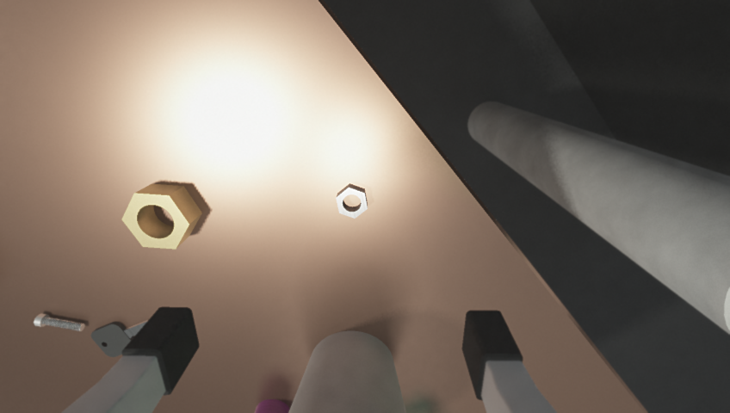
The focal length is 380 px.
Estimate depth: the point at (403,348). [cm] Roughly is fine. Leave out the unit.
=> 25
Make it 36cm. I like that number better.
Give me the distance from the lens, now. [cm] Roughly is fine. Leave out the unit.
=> 25
